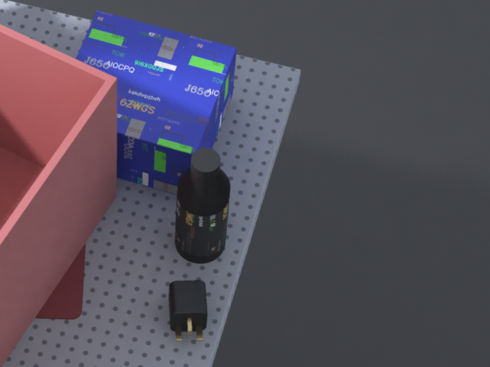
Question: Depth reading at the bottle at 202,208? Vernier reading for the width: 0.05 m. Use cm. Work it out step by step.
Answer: True size = 5.0 cm (from the question)
Edge pixels: (176, 204), (228, 207)
Size in pixels = sqrt((228 - 176)^2 + (207 - 204)^2) = 52 px
Focal length ≈ 2050 px
Depth = focal length * true size / size in pixels = 2050 * 5.0 / 52 = 197.1 cm
